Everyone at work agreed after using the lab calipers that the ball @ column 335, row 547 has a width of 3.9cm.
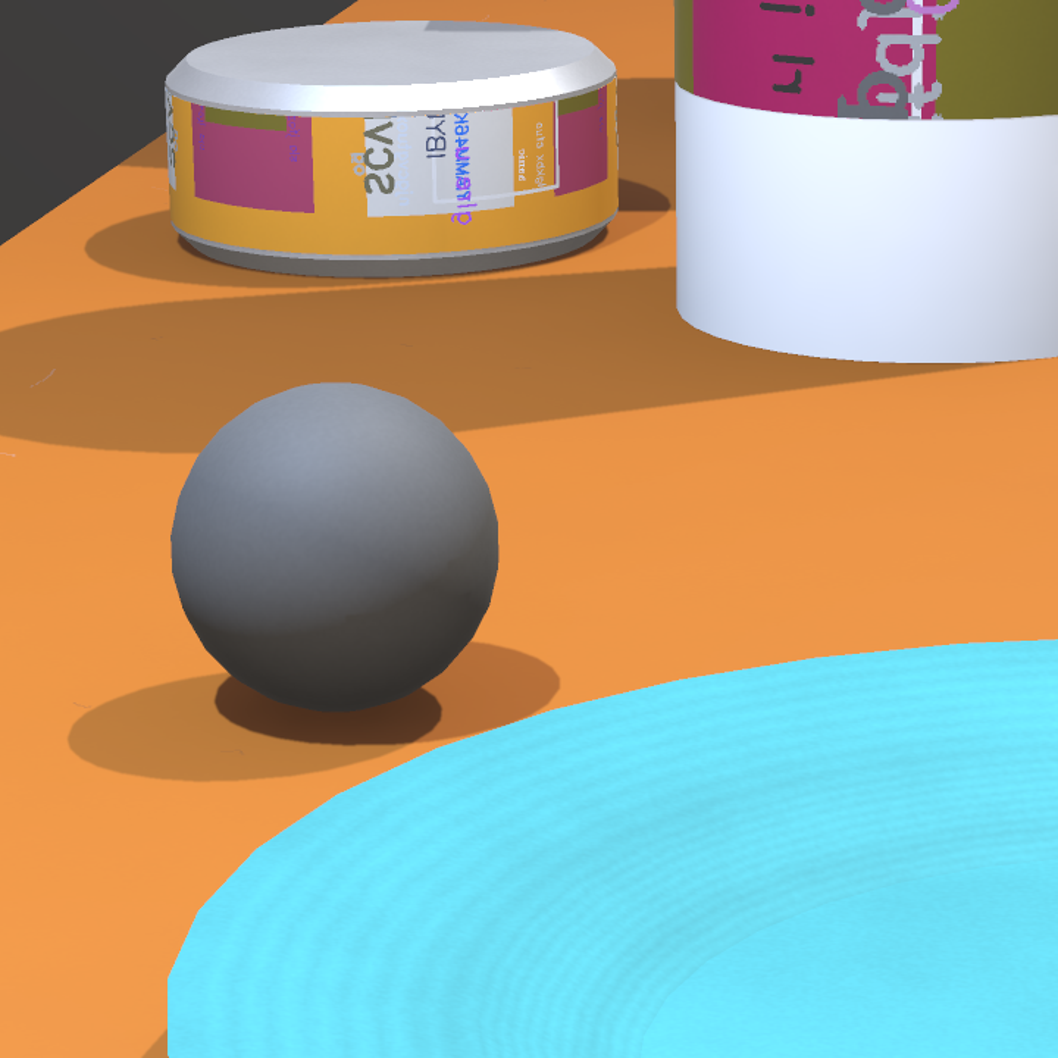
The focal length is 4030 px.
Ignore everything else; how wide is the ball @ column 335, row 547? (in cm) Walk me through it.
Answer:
True size: about 3.9 cm (from the question)
Answer: 3.9 cm
